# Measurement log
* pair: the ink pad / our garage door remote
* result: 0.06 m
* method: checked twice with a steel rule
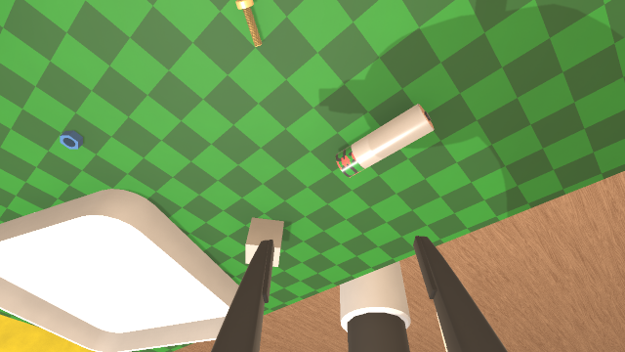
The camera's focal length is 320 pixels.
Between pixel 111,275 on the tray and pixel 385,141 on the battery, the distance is 0.367 m.
